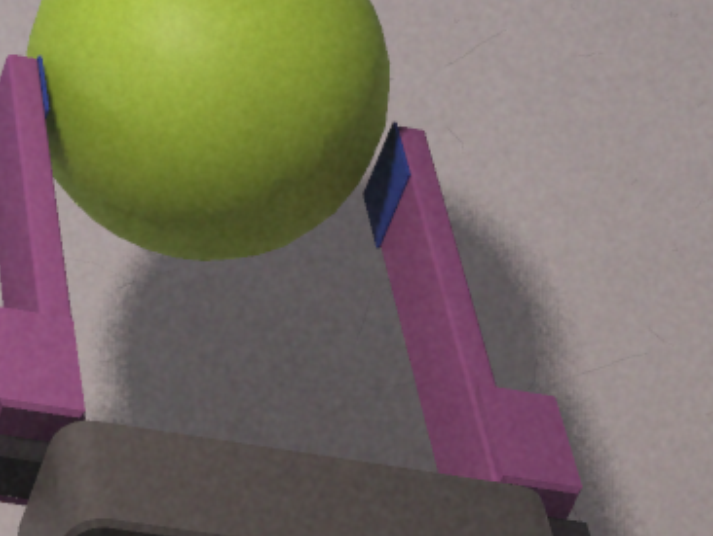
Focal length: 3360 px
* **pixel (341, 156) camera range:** 28.4in
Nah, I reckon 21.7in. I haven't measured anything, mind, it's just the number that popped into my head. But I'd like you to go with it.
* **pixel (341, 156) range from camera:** 28.4in
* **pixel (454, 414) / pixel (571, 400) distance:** 6.3in
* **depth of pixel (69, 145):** 28.3in
